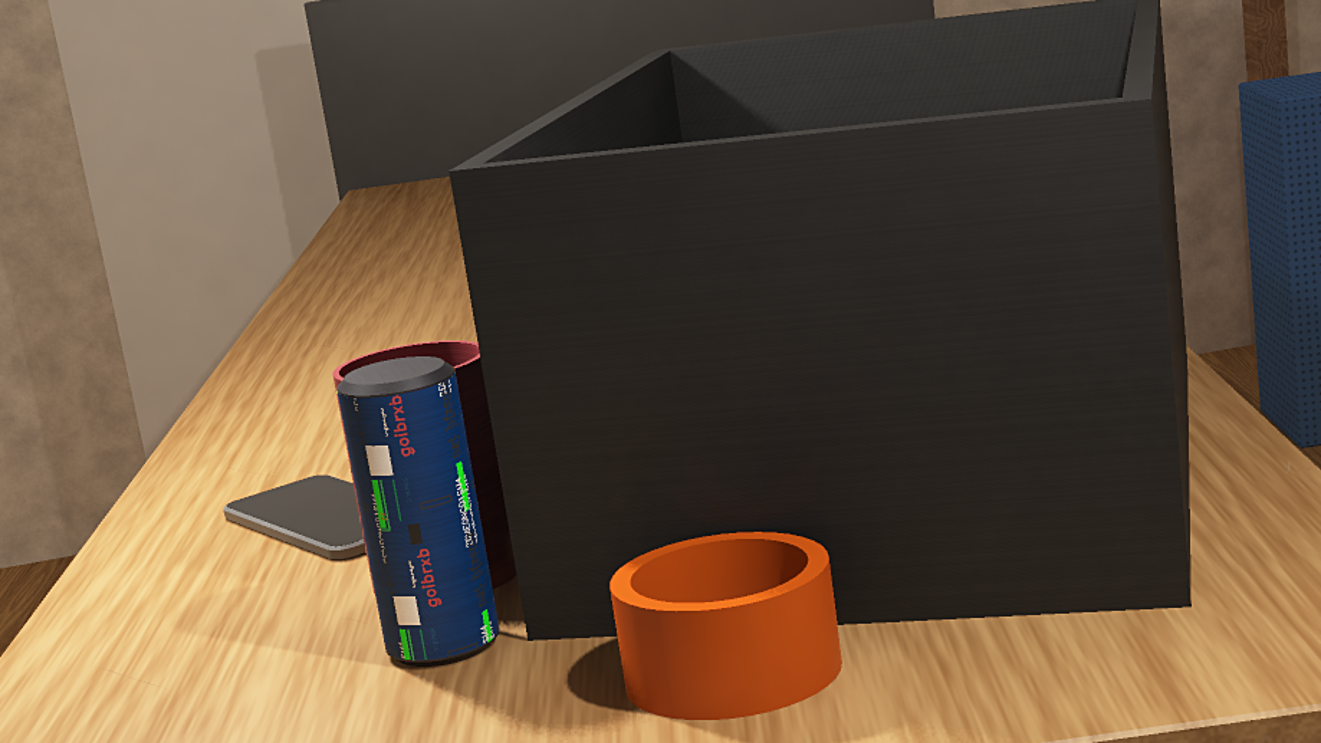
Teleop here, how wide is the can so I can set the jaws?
approximately 0.052 m
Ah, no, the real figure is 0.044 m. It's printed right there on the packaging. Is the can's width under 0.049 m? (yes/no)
yes
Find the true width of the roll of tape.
approximately 0.077 m
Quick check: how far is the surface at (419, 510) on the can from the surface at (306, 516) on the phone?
approximately 0.229 m
